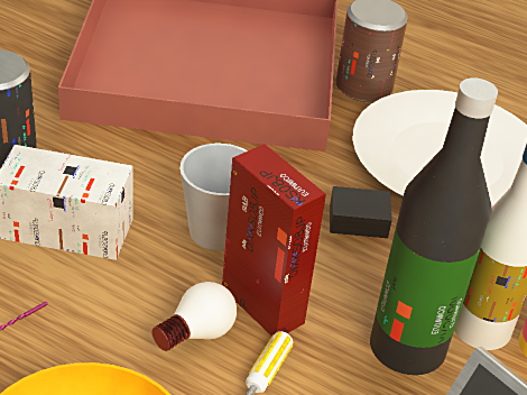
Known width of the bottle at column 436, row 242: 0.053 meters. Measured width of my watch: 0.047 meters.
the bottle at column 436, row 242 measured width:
0.053 meters
